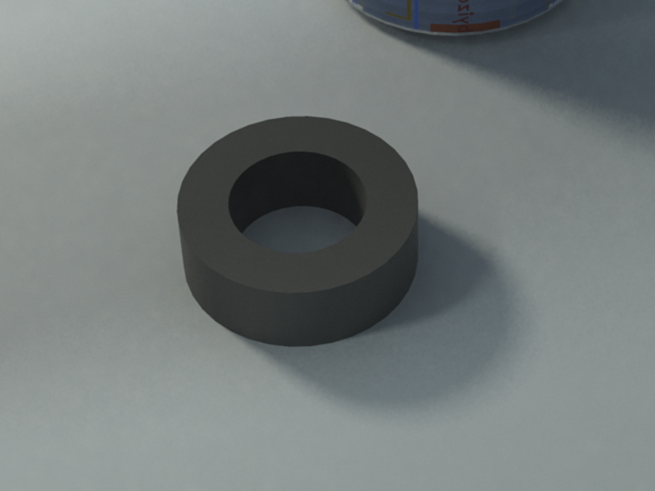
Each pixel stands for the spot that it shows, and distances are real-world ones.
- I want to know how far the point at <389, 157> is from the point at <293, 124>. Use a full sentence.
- In the real scene, the point at <389, 157> and the point at <293, 124> are separated by 2.5 cm, point to point.
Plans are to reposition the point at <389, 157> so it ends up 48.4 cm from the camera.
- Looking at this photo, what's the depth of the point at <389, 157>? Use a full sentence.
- The distance between the lens and the point at <389, 157> is 47.2 cm.
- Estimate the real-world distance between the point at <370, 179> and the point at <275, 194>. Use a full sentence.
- As the crow flies, the point at <370, 179> to the point at <275, 194> is 2.8 cm.
